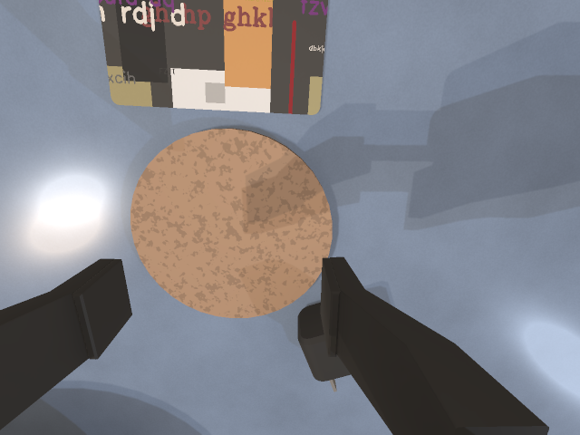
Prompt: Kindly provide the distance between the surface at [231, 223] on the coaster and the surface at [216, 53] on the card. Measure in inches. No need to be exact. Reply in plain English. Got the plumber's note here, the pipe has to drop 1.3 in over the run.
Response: 3 in or so.

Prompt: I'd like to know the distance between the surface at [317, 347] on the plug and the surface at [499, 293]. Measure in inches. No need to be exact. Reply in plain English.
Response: 4 in

